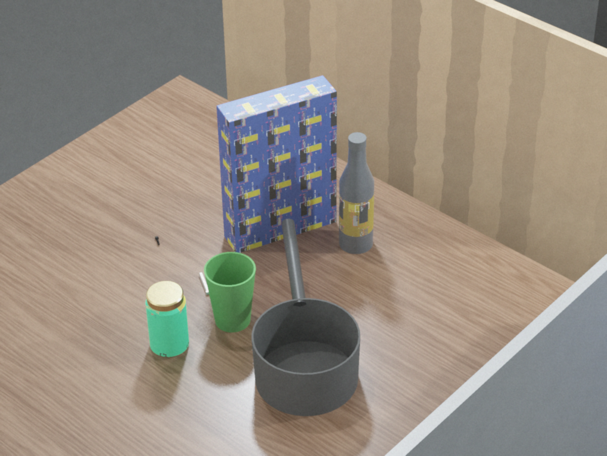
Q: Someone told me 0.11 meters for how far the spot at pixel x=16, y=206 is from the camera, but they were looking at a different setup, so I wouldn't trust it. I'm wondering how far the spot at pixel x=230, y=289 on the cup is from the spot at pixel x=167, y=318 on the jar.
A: ~0.11 meters
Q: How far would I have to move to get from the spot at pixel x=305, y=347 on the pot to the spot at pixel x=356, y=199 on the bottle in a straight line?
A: ~0.28 meters
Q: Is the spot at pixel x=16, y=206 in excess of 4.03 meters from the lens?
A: No
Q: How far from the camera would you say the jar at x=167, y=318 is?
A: ~2.43 meters
